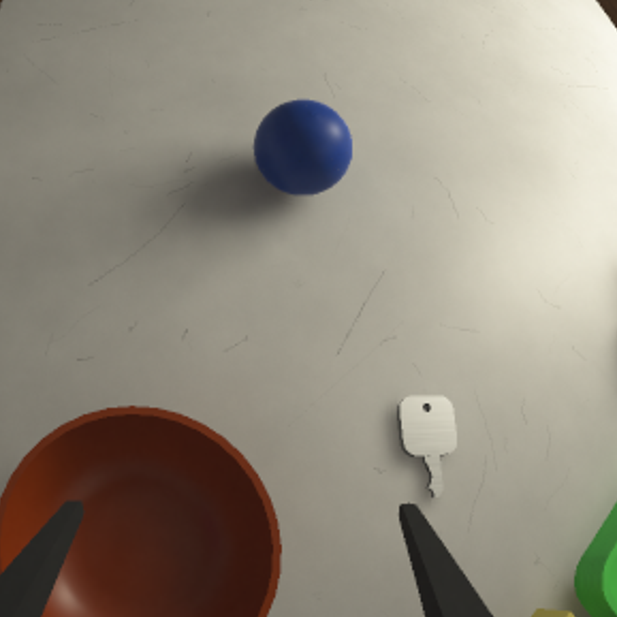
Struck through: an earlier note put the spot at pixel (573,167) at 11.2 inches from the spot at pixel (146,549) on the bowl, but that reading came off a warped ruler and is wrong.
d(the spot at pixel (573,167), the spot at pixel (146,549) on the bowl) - 13.7 inches
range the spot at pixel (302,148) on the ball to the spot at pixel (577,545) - 9.1 inches
